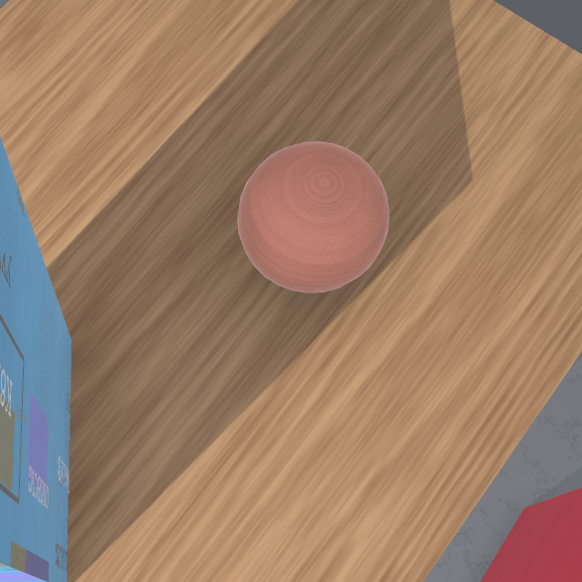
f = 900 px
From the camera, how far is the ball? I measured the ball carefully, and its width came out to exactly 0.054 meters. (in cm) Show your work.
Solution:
Actual size = 5.4 cm, as given
Opposite edges: (245, 251), (380, 183)
Size in the image = sqrt((380 - 245)^2 + (251 - 183)^2) = 151 px
Distance = focal length * actual size / size in the image = 900 * 5.4 / 151 = 32.2 cm
